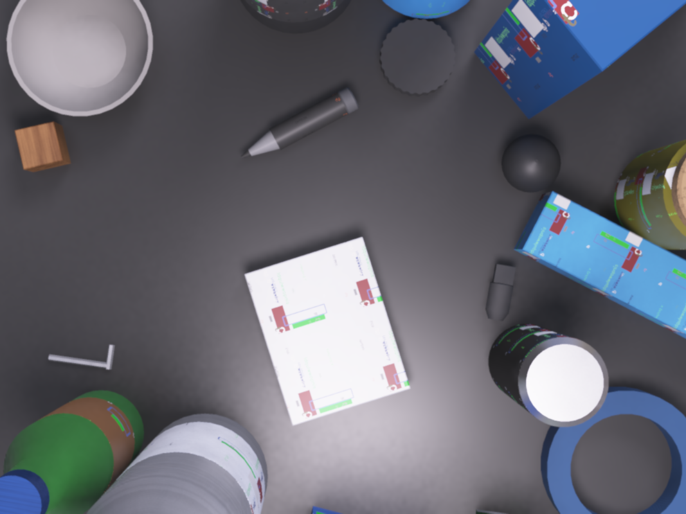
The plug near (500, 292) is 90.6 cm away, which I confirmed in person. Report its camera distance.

90.6 cm

